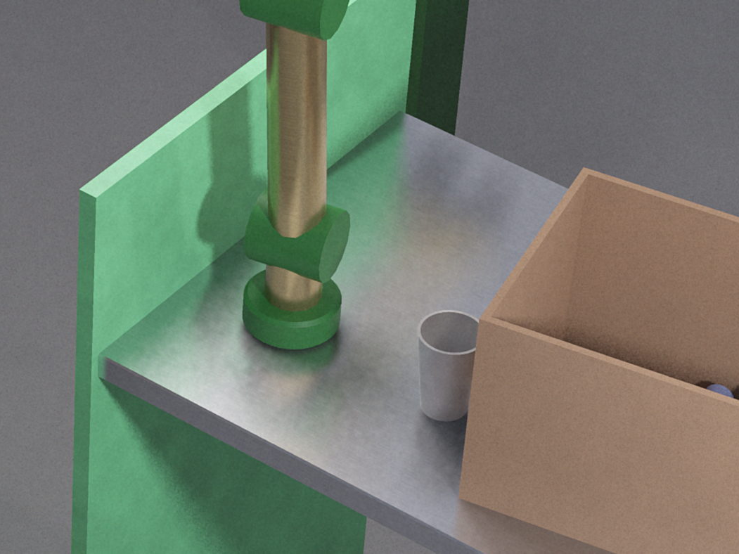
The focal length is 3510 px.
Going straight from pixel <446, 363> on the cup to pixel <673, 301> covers 0.24 m.
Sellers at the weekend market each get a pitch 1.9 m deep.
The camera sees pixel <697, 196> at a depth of 5.25 m.
